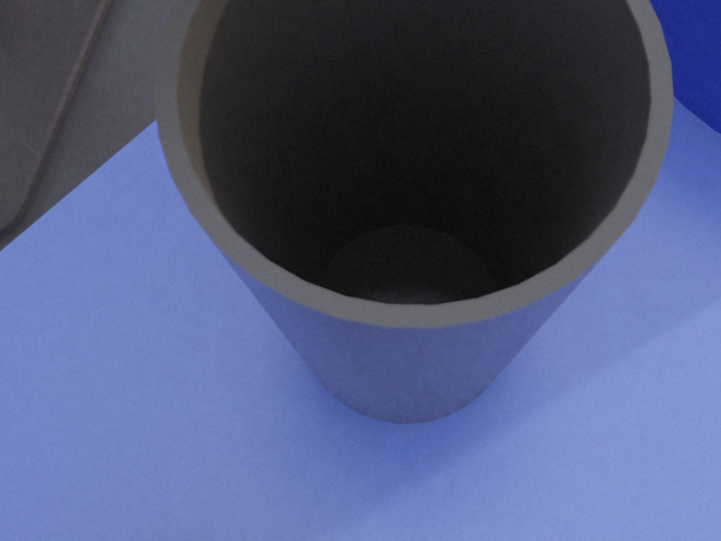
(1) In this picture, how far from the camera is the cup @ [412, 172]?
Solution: about 24 cm
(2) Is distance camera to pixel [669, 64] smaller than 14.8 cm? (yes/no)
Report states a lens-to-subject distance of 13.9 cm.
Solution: yes
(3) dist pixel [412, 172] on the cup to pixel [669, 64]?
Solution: about 8.5 cm
